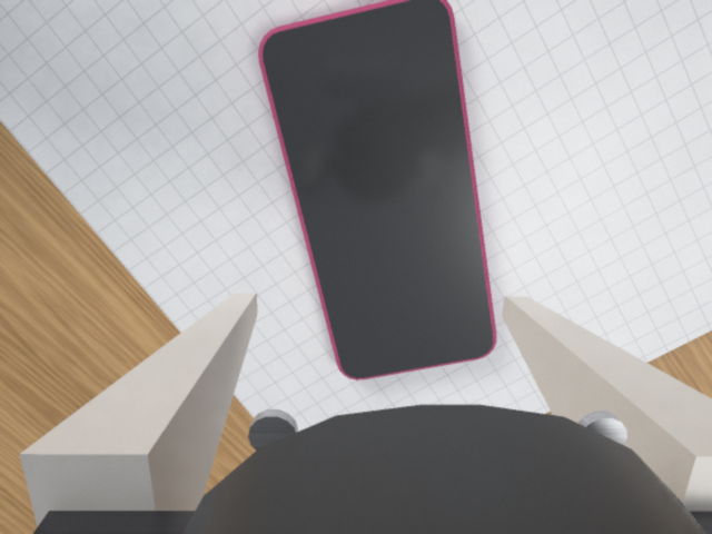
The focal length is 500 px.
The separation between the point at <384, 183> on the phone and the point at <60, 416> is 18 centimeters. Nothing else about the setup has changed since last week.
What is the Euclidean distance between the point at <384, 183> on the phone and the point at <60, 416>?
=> 18 centimeters
